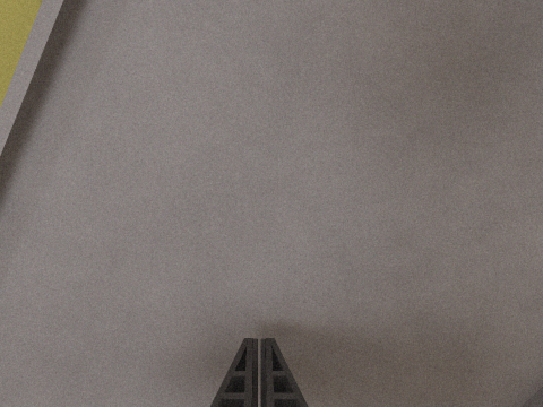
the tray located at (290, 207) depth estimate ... 0.128 meters
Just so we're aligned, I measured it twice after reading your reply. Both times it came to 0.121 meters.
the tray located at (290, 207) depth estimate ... 0.121 meters
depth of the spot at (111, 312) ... 0.13 meters
